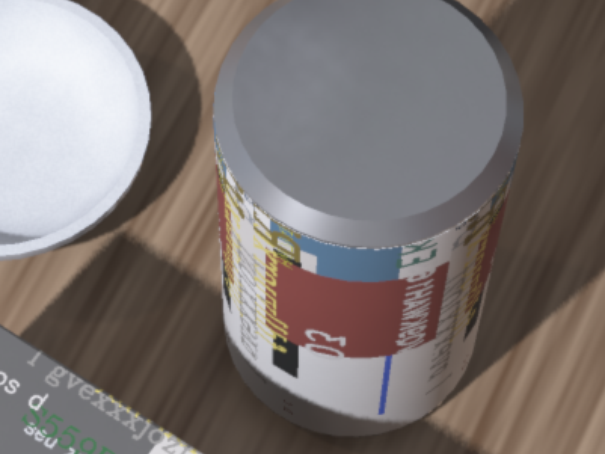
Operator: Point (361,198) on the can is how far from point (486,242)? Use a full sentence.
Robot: Measured point to point, point (361,198) on the can and point (486,242) are 4.2 centimeters apart.
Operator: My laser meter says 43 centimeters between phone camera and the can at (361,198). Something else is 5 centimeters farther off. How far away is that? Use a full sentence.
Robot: It works out to 48 centimeters.
